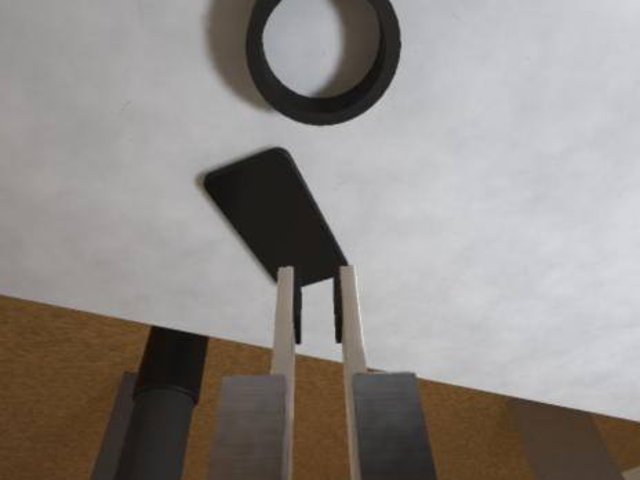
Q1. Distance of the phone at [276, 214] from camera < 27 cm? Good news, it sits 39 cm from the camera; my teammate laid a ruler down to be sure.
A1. No.

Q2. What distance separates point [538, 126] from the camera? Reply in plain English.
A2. Point [538, 126] has a depth from the camera of 35 cm.

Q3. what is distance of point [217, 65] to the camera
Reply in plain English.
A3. Point [217, 65] has a depth from the camera of 30 cm.

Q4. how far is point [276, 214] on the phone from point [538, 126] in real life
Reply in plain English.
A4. The segment joining point [276, 214] on the phone and point [538, 126] has a length of 25 cm.

